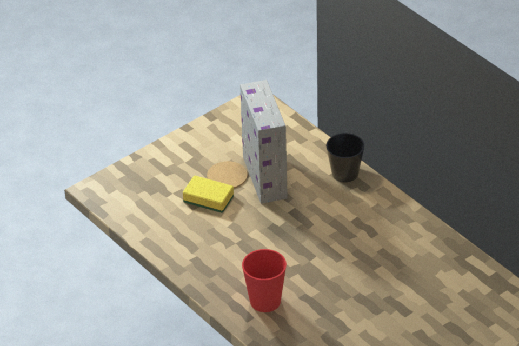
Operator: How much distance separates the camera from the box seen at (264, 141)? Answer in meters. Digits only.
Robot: 4.2
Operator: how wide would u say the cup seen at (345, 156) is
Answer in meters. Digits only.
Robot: 0.07
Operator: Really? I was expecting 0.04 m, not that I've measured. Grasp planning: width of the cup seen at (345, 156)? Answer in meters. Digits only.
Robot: 0.07
